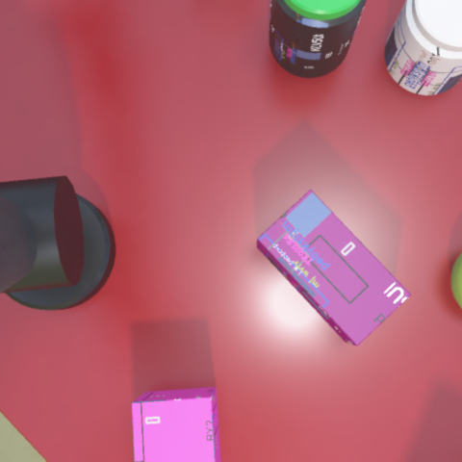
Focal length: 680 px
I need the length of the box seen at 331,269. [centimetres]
Roughly 12cm at its longest.

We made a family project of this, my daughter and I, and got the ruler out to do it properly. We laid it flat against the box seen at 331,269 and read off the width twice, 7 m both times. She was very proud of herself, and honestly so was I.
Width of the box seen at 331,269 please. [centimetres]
It looks closer to 7cm, so I'd double-check that 7 m.

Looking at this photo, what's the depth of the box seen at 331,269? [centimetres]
It's roughly 58cm from the lens.

